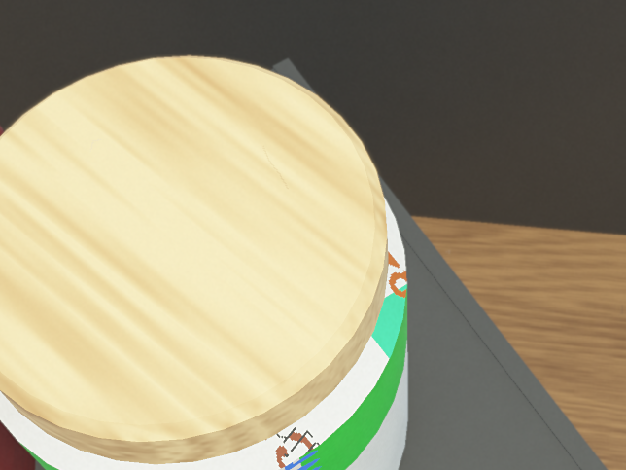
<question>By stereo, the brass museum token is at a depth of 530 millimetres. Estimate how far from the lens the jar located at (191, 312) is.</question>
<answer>178 millimetres</answer>
